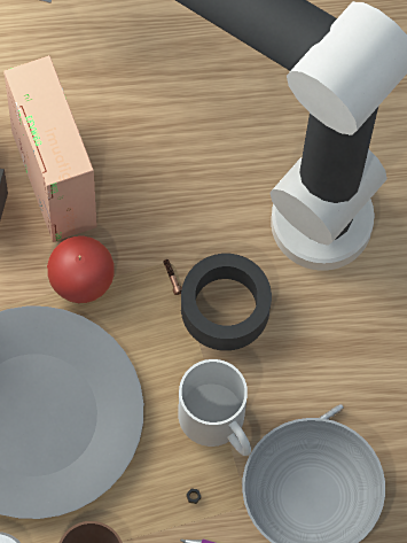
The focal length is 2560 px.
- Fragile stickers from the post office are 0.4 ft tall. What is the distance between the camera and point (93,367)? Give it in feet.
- The camera is 10.2 ft from point (93,367).
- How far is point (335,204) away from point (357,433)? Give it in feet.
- It comes to 0.9 ft.
